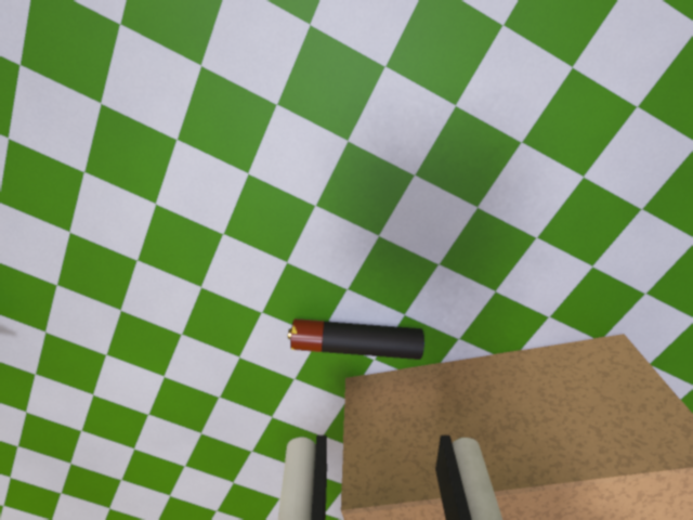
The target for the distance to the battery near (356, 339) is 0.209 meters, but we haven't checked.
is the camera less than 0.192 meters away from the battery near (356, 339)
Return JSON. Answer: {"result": true}
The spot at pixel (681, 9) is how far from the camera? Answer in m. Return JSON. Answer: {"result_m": 0.114}
